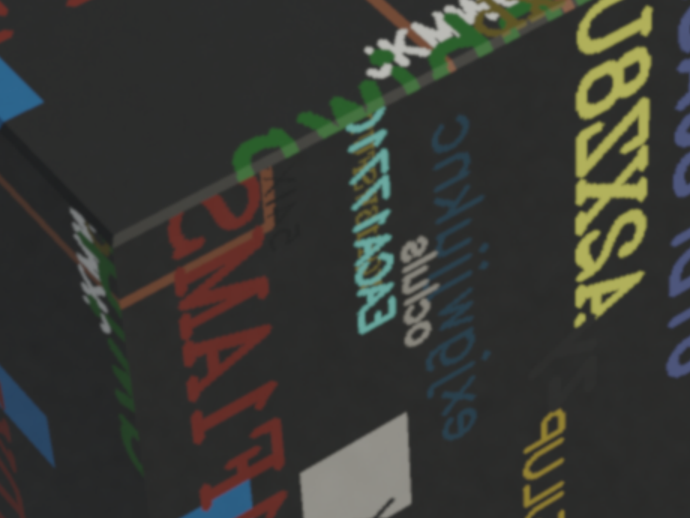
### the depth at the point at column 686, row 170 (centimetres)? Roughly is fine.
38 cm

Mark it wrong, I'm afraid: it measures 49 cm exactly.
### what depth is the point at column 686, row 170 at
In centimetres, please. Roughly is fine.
49 cm

